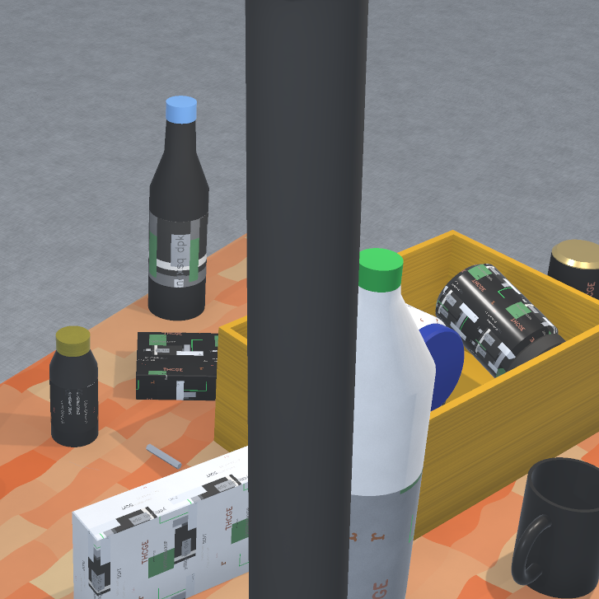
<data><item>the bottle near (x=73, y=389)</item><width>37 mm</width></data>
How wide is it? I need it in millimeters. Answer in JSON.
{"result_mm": 37}
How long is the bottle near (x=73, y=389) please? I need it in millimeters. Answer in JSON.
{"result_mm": 99}
